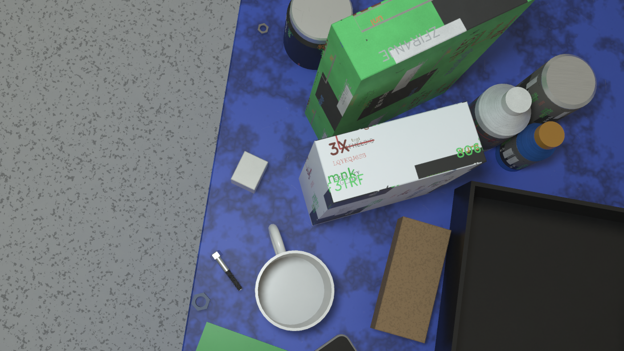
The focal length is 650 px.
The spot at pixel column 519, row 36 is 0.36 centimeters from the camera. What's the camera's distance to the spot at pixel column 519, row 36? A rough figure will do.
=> 0.36 centimeters can't be right. It looks like about 88 centimeters.
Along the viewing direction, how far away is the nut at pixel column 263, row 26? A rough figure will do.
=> 84 centimeters
